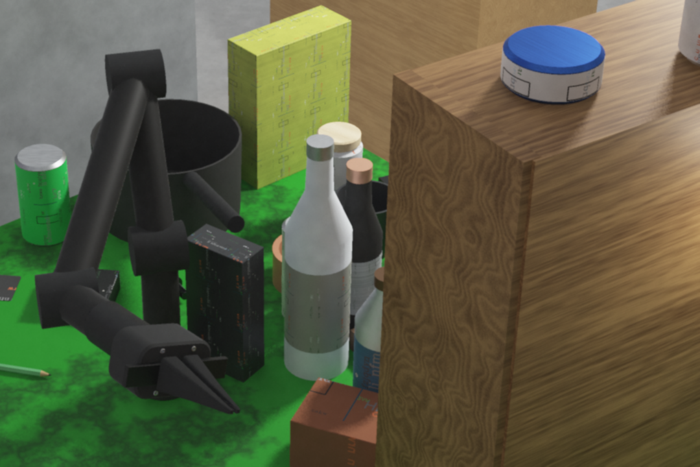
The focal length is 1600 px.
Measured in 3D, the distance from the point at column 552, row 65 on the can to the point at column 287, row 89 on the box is 0.89 m.
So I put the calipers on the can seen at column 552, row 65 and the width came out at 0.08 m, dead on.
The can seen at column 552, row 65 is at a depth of 1.26 m.
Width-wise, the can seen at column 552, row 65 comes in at 0.08 m.
